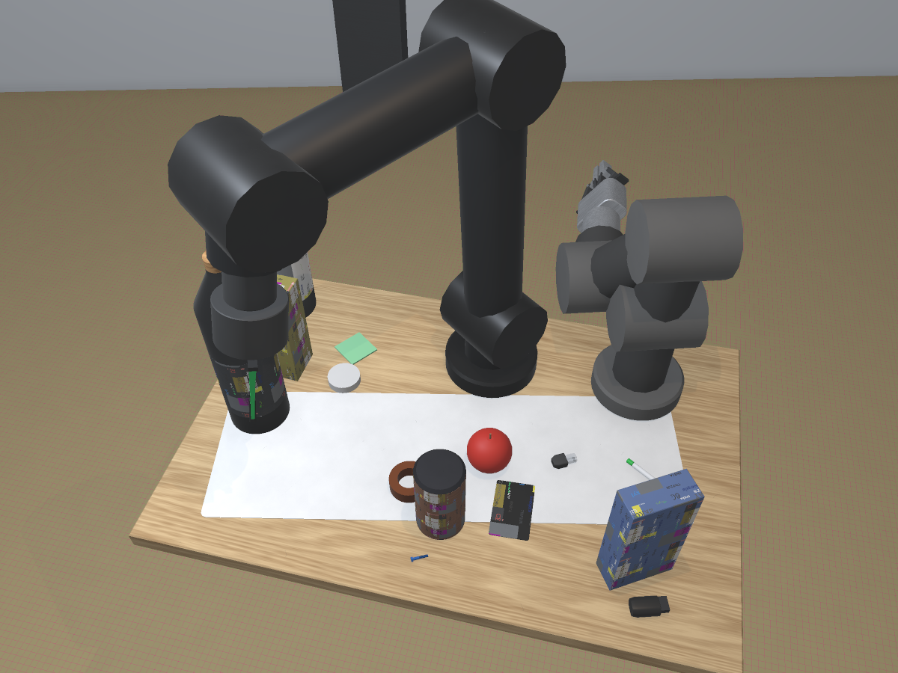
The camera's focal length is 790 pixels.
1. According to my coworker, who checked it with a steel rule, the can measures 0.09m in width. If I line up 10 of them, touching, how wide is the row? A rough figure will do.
That comes to 0.9m.
